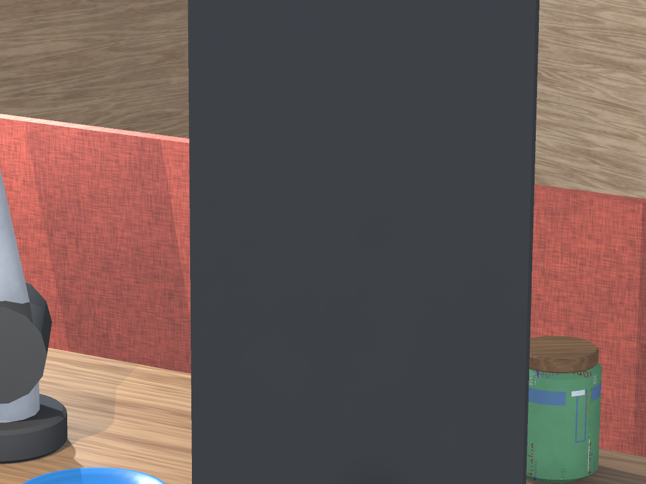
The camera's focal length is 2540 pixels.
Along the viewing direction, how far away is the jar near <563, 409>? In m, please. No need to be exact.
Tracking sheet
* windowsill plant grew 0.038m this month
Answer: 2.5m.
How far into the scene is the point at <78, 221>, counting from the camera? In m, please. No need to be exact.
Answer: 3.1m.
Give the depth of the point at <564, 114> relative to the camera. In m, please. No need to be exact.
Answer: 6.1m.
